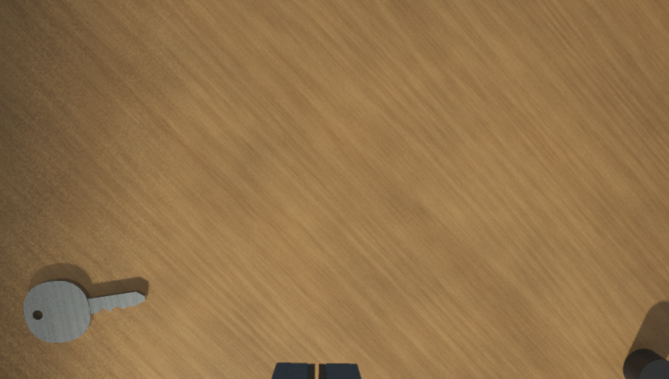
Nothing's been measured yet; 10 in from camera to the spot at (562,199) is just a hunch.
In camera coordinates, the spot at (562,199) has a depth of 9 in.
